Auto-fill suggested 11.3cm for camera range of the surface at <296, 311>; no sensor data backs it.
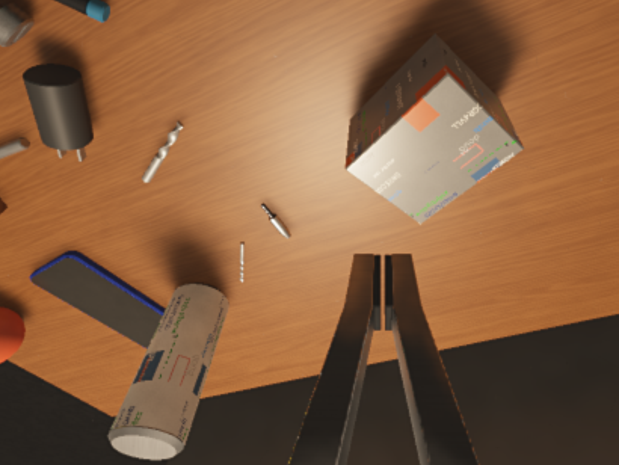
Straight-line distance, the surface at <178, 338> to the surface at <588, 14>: 36.7cm.
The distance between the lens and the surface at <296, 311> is 42.8cm.
